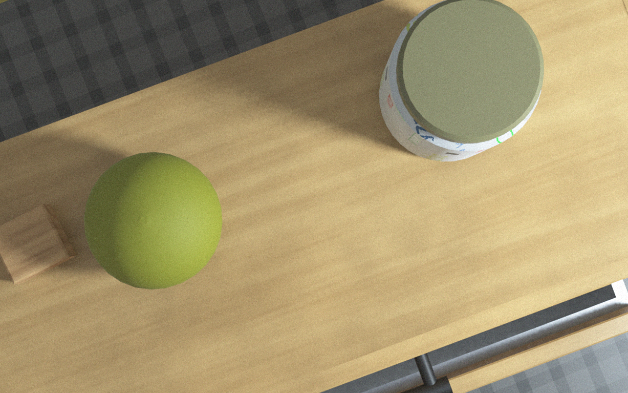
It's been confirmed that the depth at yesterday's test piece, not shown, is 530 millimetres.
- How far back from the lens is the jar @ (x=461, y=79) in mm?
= 521
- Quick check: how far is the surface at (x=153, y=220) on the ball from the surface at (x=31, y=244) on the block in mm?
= 82
